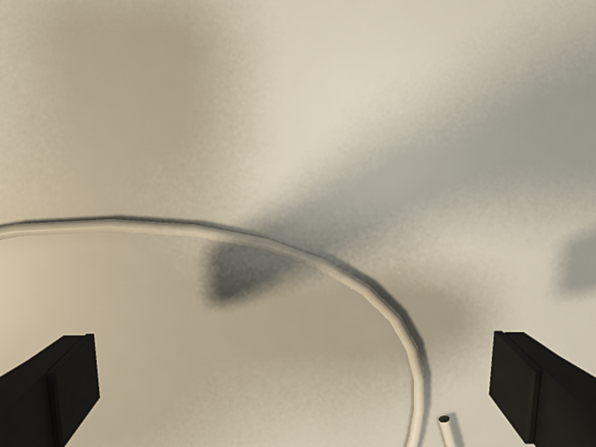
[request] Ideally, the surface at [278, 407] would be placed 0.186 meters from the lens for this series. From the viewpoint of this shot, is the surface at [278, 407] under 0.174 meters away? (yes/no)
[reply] Yes
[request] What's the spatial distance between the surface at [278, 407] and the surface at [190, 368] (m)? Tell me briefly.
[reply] About 0.029 meters.
